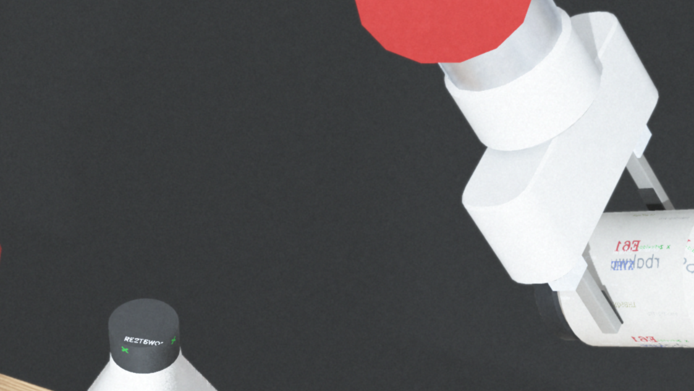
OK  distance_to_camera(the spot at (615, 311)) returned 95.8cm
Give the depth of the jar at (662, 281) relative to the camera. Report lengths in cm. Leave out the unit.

94.3

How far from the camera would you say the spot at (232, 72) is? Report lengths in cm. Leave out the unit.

234.4

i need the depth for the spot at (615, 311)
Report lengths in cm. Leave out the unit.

95.8

